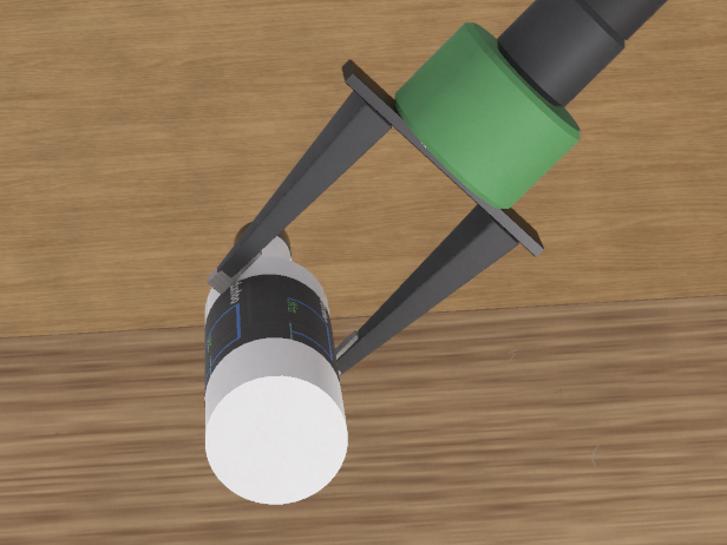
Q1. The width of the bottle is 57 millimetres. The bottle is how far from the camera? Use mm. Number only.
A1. 832

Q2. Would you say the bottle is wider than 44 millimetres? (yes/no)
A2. Yes

